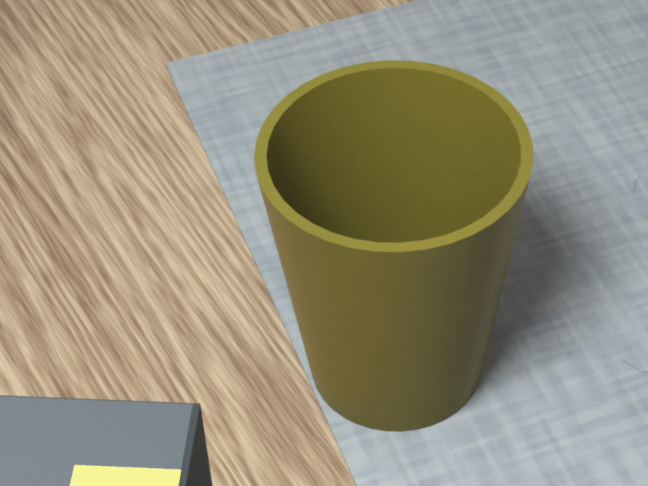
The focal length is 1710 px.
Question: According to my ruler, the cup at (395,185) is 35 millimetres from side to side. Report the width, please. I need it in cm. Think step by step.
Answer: Actual size ≈ 3.5 cm, as given
No estimate is needed, so the answer is 3.5 cm.
